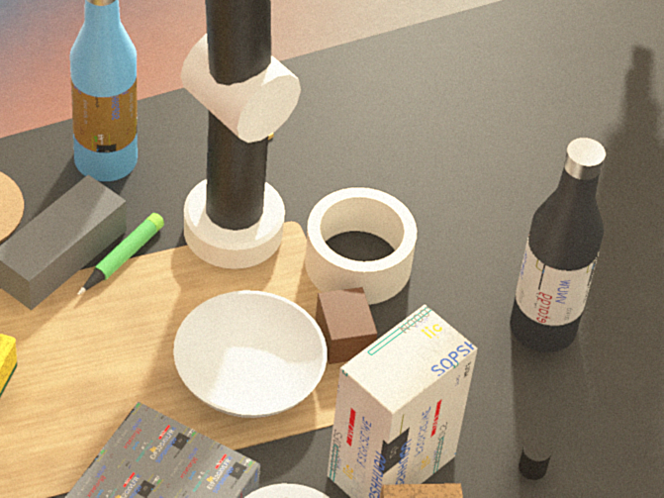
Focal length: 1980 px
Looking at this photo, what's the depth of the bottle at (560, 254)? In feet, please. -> 5.4
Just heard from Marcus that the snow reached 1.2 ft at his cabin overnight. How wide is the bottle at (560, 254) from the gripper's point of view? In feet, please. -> 0.2
